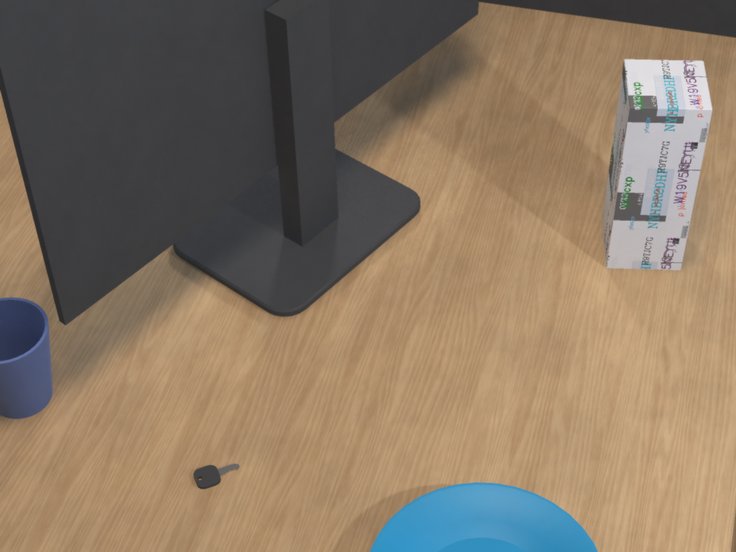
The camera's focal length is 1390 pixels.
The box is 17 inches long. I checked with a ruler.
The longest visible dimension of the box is 17 inches.
